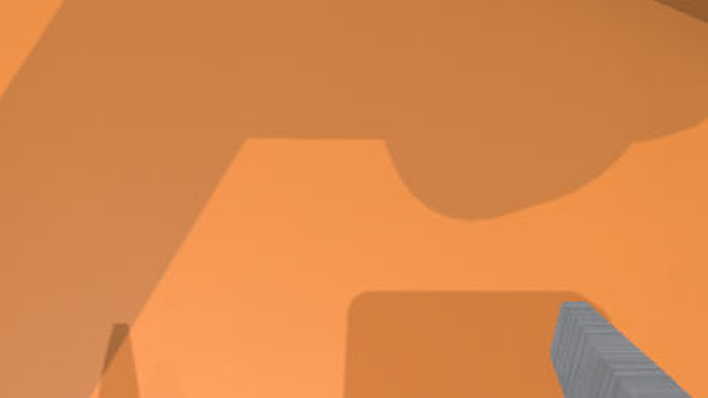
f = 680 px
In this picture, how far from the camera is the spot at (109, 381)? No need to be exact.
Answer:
Depth: 0.17 m.
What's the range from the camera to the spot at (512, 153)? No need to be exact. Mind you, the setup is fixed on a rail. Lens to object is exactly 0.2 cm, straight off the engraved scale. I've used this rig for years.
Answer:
It looks closer to 0.2 m, so I'd double-check that 0.2 cm.
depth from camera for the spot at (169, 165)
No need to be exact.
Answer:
The depth is 0.19 m.
